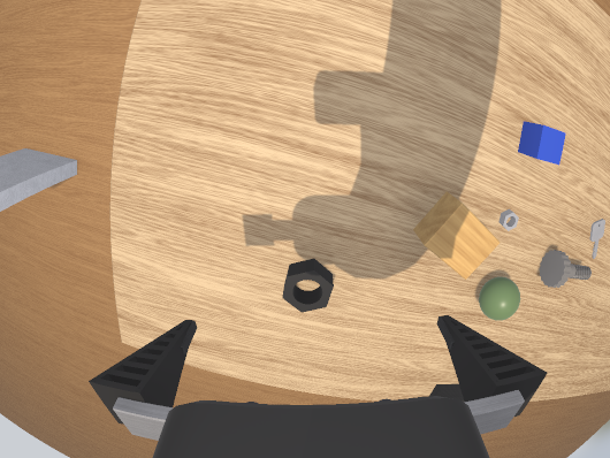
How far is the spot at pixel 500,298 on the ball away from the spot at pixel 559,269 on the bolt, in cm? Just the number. 7.7
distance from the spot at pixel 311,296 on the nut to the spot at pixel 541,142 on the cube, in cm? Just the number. 23.5
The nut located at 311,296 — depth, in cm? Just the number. 26.8
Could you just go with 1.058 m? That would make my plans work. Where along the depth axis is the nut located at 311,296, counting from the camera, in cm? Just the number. 26.8
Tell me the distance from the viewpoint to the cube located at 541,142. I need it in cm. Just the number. 18.6
